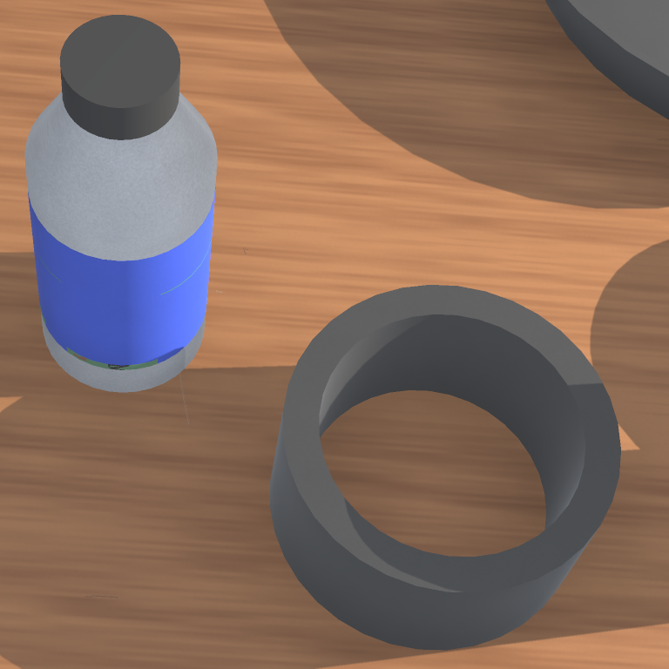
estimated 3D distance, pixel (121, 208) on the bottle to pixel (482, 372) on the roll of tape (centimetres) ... 13
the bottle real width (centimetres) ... 5
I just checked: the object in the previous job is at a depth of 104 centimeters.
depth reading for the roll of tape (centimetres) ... 47
